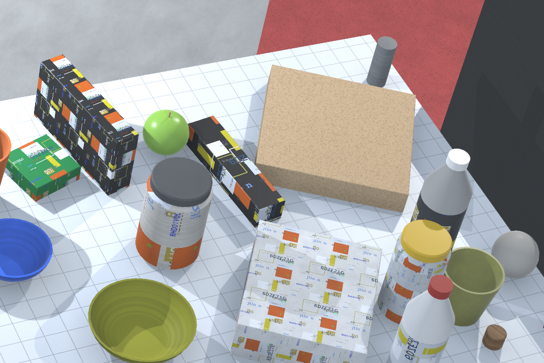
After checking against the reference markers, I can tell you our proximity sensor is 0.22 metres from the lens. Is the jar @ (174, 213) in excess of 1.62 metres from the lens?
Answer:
yep
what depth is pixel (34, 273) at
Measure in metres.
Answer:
I'd say 2.47 metres.
